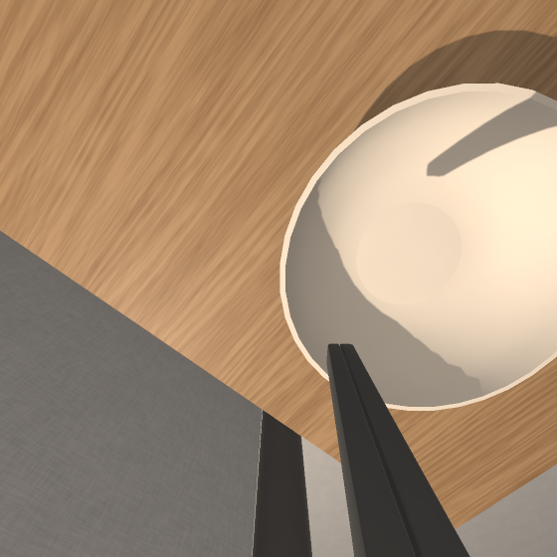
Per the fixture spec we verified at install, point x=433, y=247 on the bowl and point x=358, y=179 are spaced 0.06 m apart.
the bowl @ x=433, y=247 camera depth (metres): 0.16
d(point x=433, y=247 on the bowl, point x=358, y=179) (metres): 0.06
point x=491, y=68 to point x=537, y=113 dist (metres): 0.05
